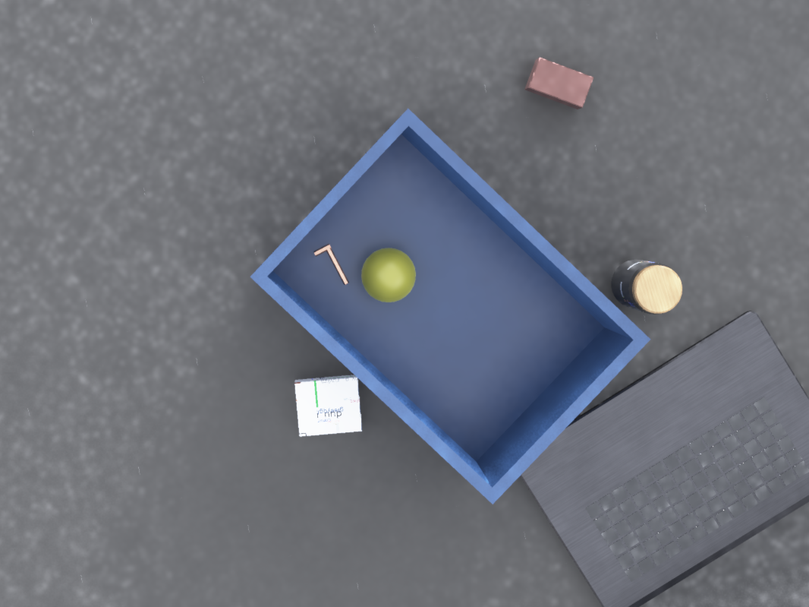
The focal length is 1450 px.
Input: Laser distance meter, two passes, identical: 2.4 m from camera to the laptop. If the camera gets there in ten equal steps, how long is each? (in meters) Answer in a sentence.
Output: It works out to 0.24 m.
